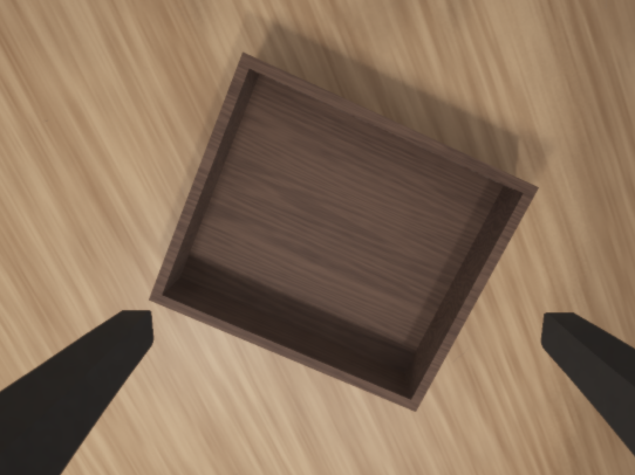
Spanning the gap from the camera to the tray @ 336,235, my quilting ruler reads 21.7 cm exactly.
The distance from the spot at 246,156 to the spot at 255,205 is 2.1 cm.
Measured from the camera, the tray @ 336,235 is 21.7 cm away.
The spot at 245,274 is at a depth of 22.3 cm.
